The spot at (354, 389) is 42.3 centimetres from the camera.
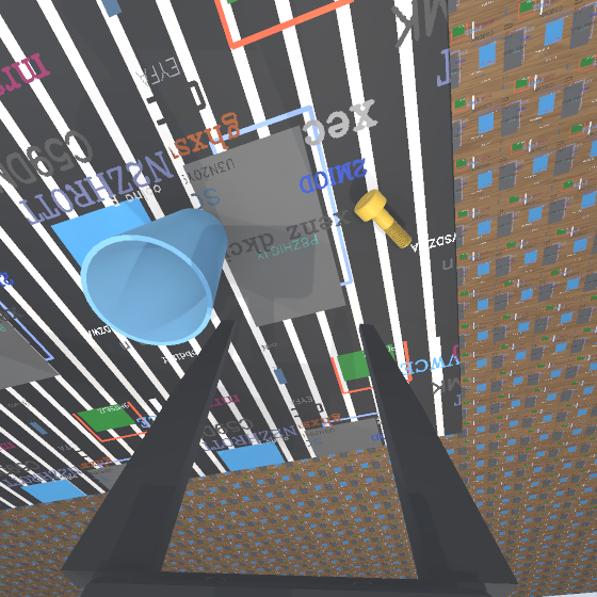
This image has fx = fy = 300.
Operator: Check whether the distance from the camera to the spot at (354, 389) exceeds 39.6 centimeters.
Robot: Yes
